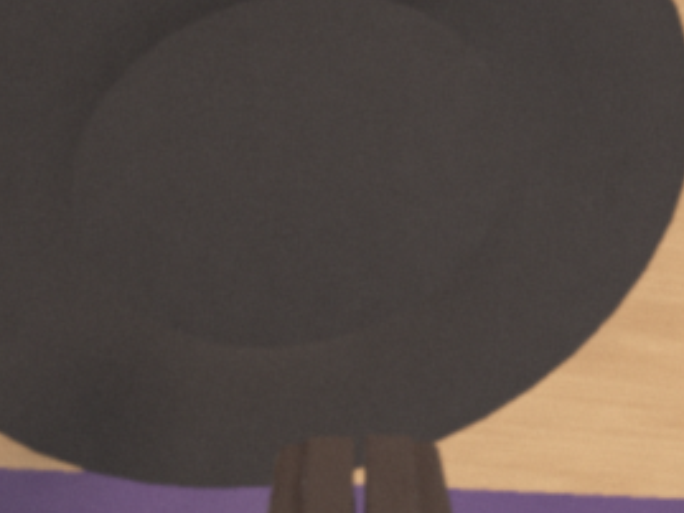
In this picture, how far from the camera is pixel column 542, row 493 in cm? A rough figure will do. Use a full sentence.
The camera is separated from pixel column 542, row 493 by 30 cm.

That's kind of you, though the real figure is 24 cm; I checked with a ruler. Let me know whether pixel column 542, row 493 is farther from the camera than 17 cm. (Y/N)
Y.

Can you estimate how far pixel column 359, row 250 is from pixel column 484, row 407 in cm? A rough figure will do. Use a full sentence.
Measured point to point, pixel column 484, row 407 and pixel column 359, row 250 are 4 cm apart.

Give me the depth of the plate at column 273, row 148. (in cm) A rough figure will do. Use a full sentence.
Relative to the camera, the plate at column 273, row 148 sits at a depth of 15 cm.

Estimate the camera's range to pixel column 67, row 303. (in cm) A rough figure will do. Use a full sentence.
The depth at pixel column 67, row 303 is 16 cm.

